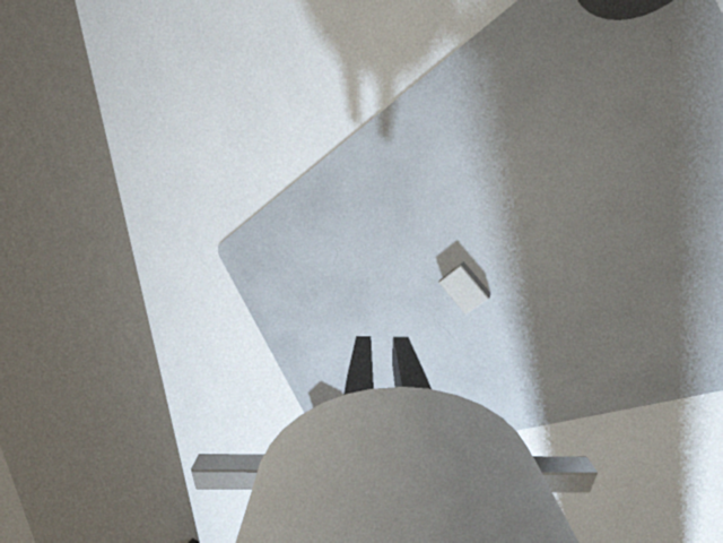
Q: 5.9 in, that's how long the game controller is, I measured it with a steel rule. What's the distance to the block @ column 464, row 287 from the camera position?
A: 8.7 in
